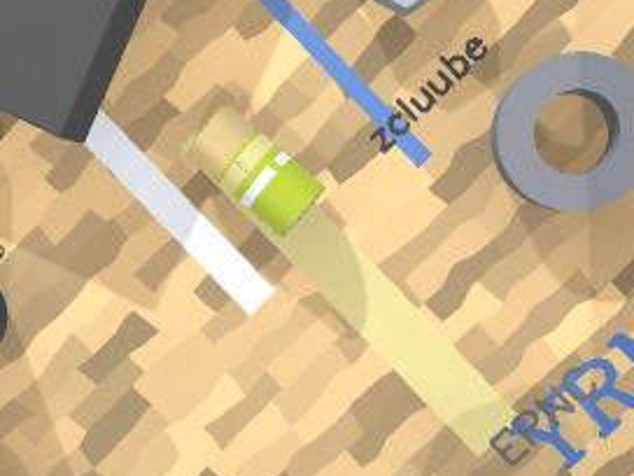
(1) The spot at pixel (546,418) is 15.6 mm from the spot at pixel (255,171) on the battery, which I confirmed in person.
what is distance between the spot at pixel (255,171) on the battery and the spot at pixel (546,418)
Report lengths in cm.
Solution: Roughly 15.6 cm. The 15.6 mm figure must have the wrong number or unit.
